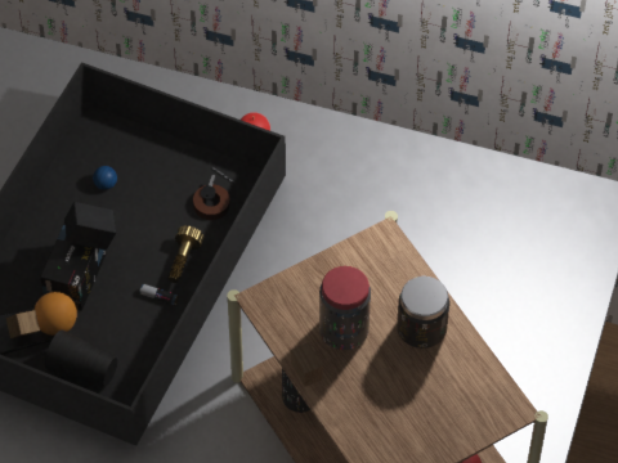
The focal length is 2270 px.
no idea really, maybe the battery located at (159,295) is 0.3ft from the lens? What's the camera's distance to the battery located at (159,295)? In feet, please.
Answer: The battery located at (159,295) sits about 12.8ft away.
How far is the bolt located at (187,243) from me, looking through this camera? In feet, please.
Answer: It's 12.9ft away.
